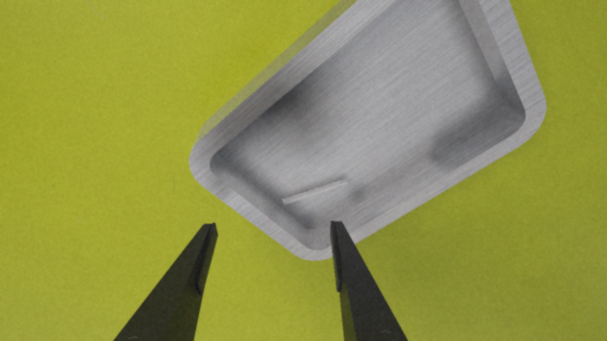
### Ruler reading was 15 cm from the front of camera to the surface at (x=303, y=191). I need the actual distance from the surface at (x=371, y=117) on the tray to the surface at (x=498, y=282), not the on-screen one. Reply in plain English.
The Euclidean distance from the surface at (x=371, y=117) on the tray to the surface at (x=498, y=282) measures 16.2 cm.

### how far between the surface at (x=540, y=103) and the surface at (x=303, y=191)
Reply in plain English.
Taking depth into account, the surface at (x=540, y=103) and the surface at (x=303, y=191) are 10 cm apart.

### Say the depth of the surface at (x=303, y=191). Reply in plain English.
The distance from the camera to the surface at (x=303, y=191) is 15 cm.

